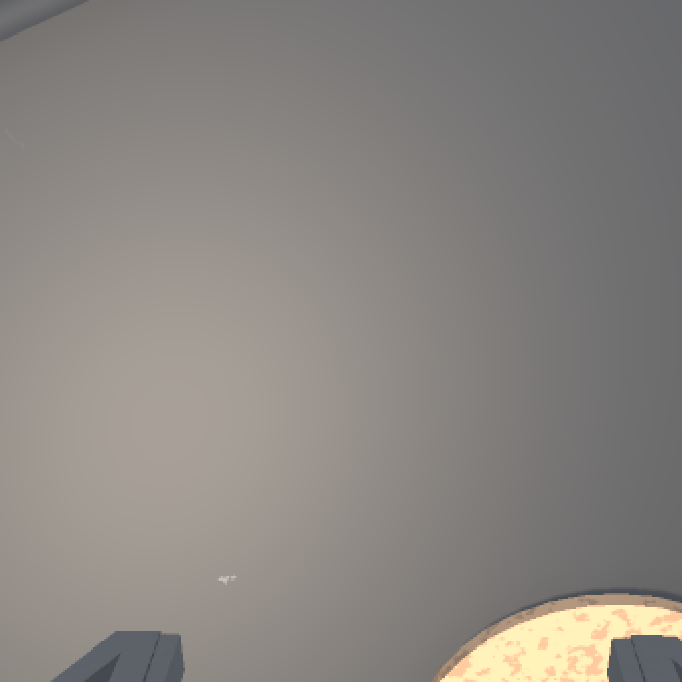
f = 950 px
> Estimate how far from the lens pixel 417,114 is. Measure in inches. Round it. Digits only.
7
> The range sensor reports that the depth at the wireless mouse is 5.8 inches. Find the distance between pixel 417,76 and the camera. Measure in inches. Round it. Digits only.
7
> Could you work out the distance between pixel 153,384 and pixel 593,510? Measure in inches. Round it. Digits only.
4
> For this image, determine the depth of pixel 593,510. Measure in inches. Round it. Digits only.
8
